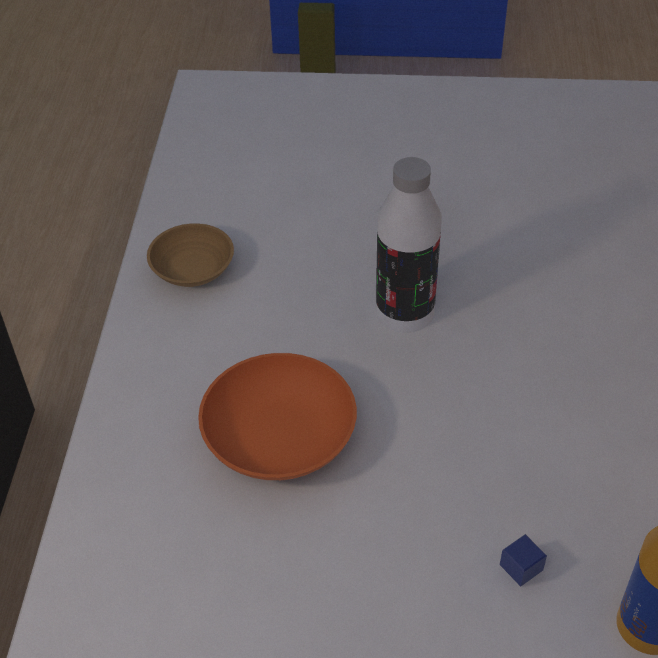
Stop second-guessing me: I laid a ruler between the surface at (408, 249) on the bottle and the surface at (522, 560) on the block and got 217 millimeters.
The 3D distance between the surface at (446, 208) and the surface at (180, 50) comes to 1283 millimeters.
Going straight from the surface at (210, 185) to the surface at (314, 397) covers 252 millimeters.
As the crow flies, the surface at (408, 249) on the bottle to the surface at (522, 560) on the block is 217 millimeters.
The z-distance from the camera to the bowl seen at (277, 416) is 721 millimeters.
